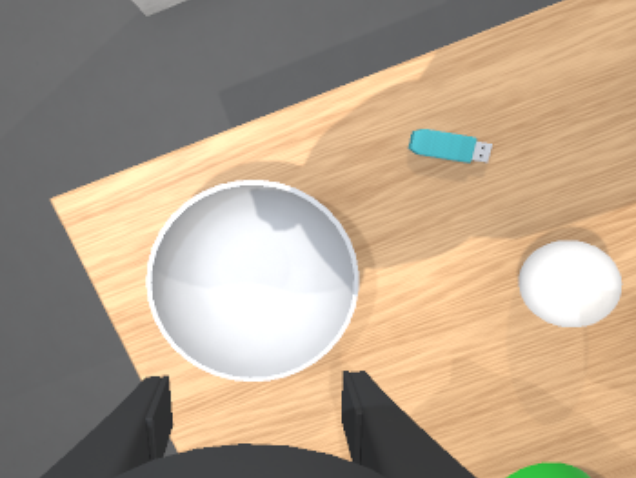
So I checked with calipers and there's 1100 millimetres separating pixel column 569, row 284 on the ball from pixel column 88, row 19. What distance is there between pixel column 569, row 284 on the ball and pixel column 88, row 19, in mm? I get 1100 millimetres.
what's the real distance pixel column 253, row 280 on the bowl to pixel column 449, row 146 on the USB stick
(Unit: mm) It comes to 143 millimetres.
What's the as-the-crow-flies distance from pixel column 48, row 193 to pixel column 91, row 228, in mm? I get 947 millimetres.
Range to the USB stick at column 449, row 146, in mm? 279 millimetres.
